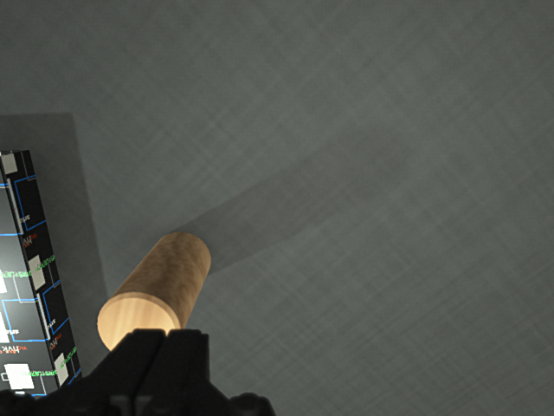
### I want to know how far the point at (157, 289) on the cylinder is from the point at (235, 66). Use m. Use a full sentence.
Taking depth into account, the point at (157, 289) on the cylinder and the point at (235, 66) are 0.103 m apart.

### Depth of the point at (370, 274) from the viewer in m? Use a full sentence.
The camera sees the point at (370, 274) at a depth of 0.195 m.

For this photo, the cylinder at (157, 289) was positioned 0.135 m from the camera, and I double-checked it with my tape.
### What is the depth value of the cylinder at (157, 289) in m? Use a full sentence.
Along the camera's viewing axis, the cylinder at (157, 289) is 0.135 m out.

